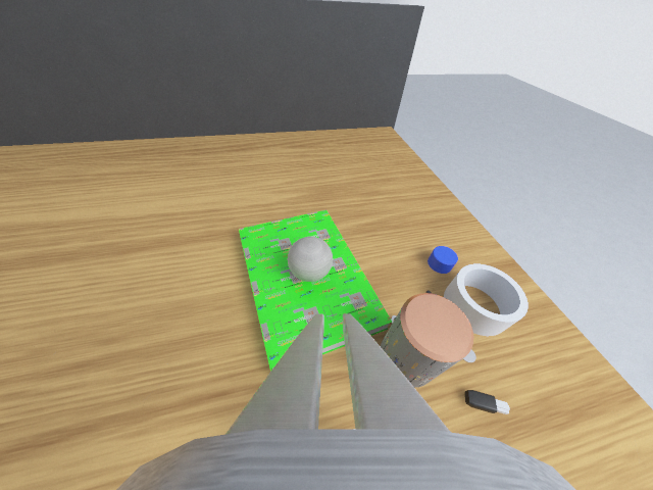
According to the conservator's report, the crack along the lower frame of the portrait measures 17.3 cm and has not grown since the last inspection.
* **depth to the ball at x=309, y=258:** 33.3 cm.
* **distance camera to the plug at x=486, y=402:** 29.4 cm.
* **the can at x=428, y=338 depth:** 24.3 cm.
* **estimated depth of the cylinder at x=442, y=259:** 41.9 cm.
